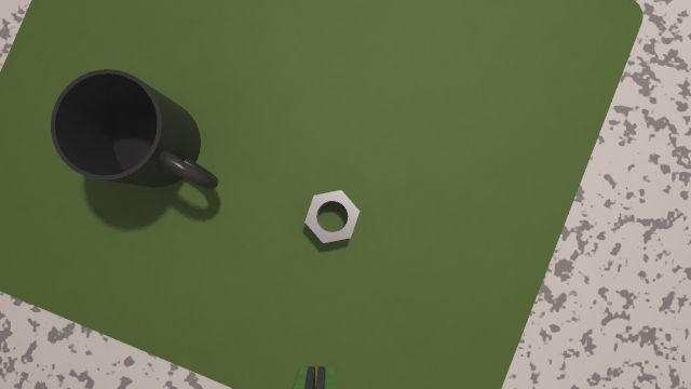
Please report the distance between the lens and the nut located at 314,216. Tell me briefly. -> Estimated at 38 cm.
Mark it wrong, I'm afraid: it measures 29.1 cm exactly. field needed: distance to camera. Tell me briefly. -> Using the given value, 29.1 cm.
